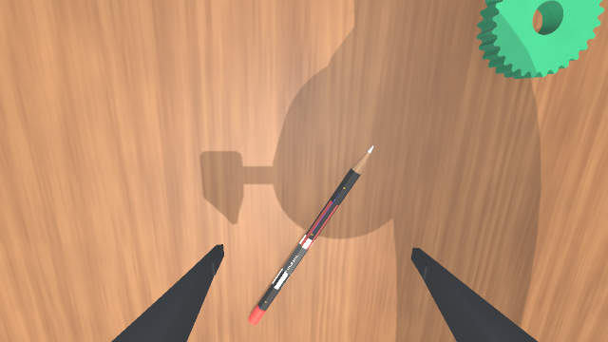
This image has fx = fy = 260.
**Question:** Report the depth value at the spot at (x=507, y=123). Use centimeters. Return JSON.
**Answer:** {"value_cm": 16}

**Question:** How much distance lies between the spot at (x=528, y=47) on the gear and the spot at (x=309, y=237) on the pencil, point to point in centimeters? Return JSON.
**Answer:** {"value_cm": 15.9}

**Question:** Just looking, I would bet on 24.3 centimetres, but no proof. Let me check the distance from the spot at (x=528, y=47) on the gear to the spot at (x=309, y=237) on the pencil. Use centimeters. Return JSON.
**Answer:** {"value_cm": 15.9}

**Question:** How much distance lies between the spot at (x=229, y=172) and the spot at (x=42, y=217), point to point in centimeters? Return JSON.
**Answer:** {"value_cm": 12.3}

